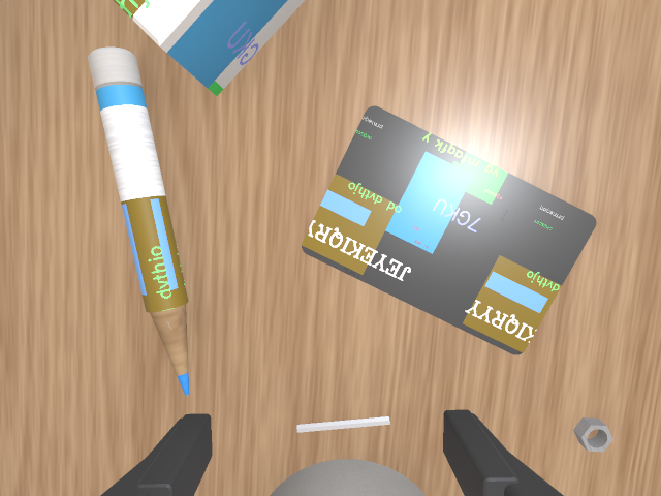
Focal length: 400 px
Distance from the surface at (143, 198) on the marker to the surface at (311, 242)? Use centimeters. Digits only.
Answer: 5.4
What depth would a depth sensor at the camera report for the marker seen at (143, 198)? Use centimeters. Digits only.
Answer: 12.3
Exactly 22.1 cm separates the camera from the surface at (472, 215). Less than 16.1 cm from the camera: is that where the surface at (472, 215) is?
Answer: nope
